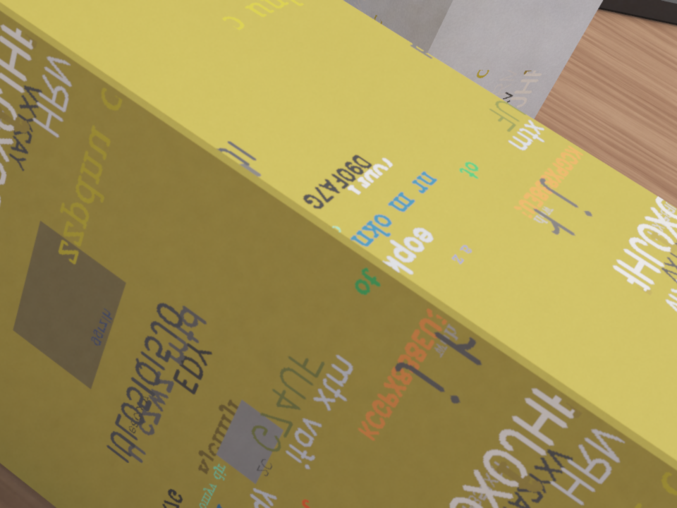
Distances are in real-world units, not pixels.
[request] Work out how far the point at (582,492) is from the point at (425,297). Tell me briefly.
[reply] Straight line: 37mm.
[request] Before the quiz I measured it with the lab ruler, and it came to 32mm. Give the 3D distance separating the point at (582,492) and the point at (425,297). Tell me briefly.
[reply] Straight line: 32mm.
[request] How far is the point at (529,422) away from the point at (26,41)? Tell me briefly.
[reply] Straight line: 86mm.
